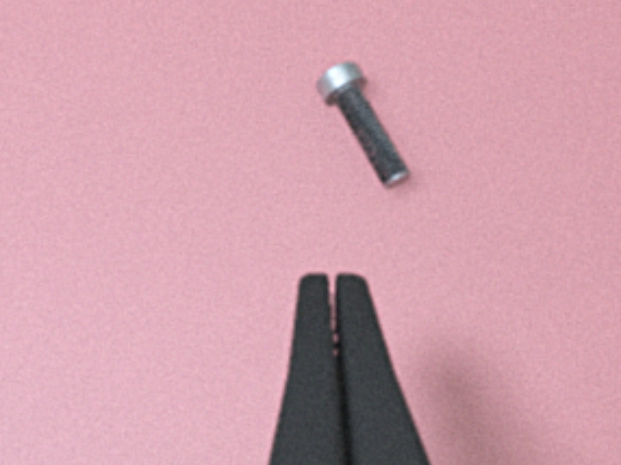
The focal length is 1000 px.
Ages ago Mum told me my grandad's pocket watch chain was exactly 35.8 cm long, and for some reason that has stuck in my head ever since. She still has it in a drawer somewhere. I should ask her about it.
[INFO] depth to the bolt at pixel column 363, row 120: 18.6 cm
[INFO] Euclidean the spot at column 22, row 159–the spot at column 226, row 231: 4 cm
